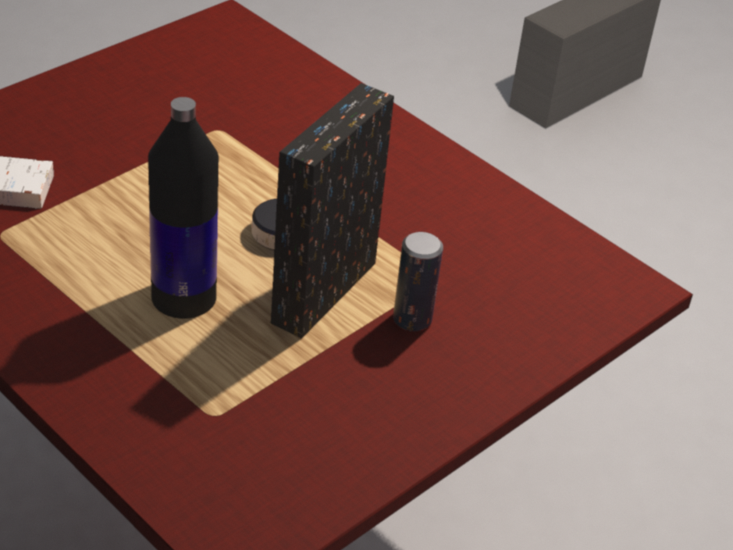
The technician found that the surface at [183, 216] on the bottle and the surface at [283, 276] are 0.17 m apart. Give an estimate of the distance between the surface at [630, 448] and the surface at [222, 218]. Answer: It comes to 1.14 m.
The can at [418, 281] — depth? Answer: 2.05 m from the camera.
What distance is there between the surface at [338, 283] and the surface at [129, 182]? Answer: It comes to 0.44 m.
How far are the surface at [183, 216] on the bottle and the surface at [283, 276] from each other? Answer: It comes to 0.17 m.
